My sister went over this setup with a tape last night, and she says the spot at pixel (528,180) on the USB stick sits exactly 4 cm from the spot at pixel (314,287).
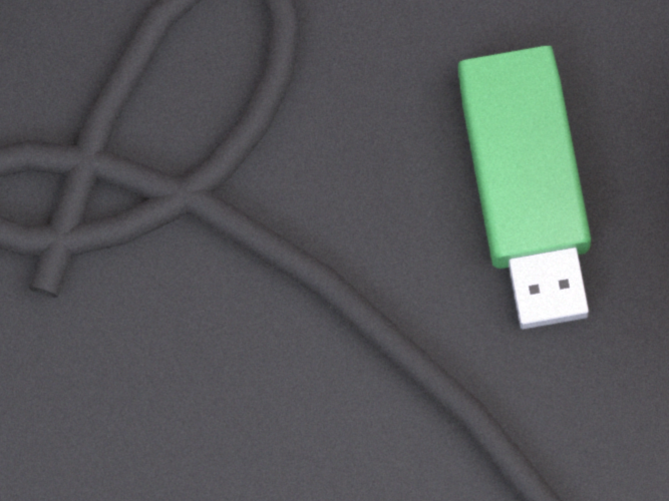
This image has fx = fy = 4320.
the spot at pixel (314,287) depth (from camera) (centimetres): 72
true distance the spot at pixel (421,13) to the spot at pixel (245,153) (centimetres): 4
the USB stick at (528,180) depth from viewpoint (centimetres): 72
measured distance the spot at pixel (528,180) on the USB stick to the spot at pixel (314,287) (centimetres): 4
